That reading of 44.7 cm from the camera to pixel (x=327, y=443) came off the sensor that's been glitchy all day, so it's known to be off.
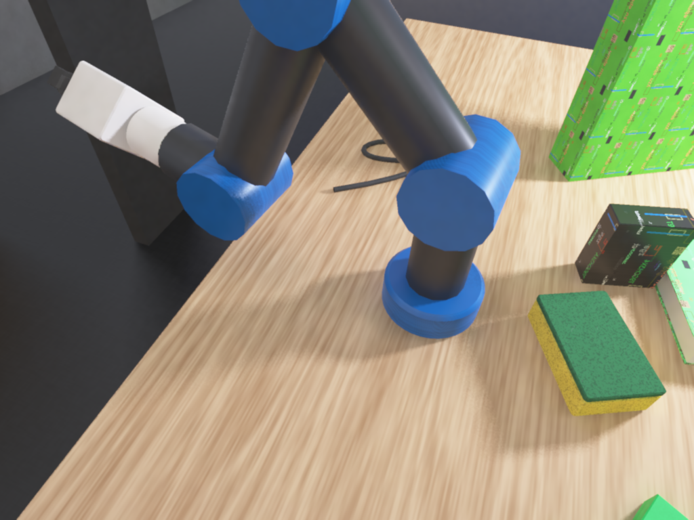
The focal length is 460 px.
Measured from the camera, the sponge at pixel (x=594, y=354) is 37.3 cm away.
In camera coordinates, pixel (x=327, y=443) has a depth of 35 cm.
